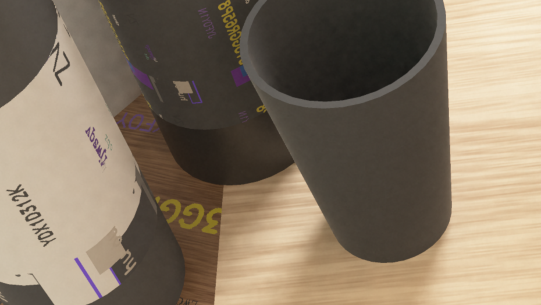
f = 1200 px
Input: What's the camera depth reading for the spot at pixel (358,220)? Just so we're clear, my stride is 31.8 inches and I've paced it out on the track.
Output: 18.6 inches
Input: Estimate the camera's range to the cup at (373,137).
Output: 16.7 inches
